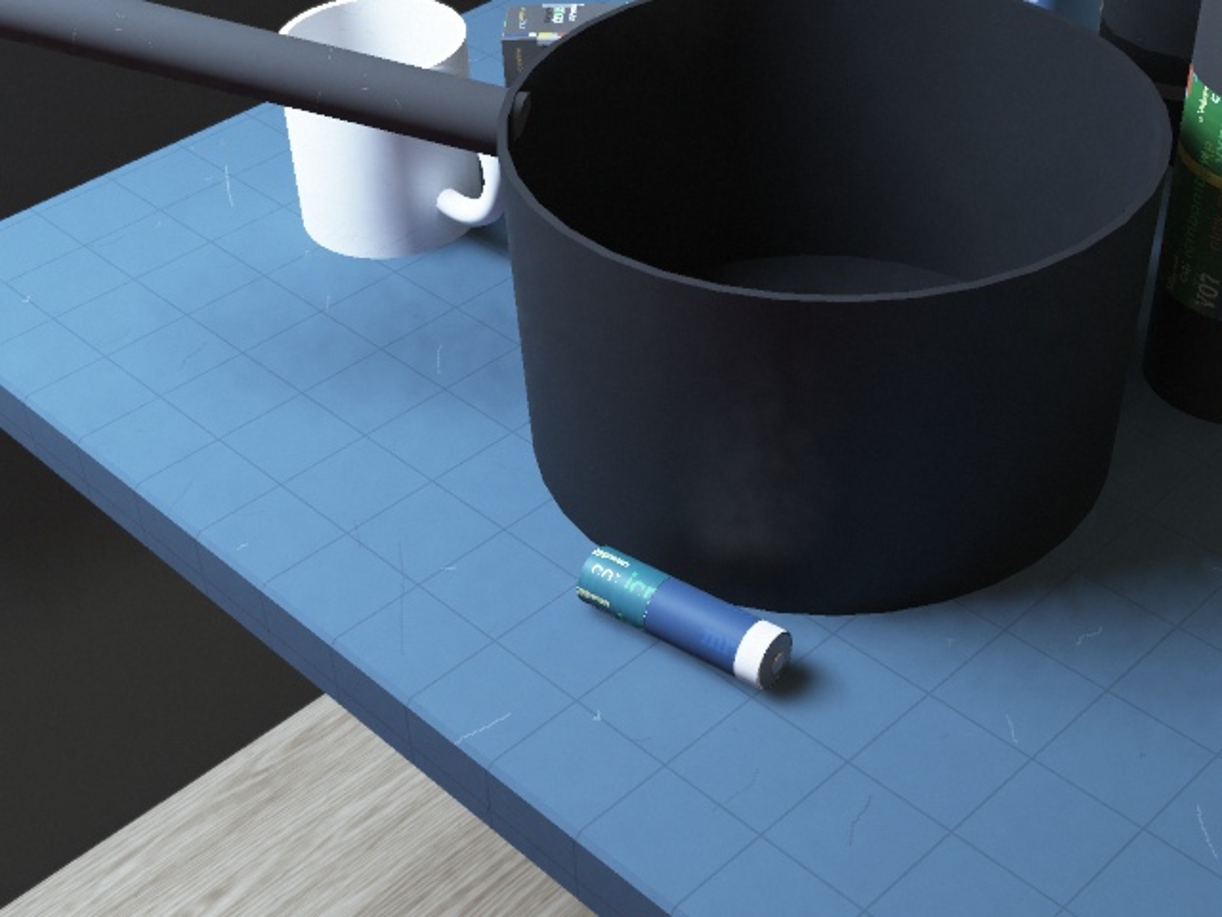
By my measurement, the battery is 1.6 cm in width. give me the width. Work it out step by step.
Real size = 1.6 cm, as given
There's nothing to calculate: the width is 1.6 cm.
